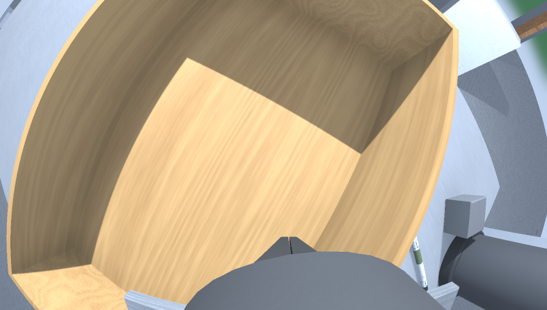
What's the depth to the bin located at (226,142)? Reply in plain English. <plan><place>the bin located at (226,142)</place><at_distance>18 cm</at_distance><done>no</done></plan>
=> 15 cm from the camera.
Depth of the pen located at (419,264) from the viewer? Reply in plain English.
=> Maybe 15.8 cm.
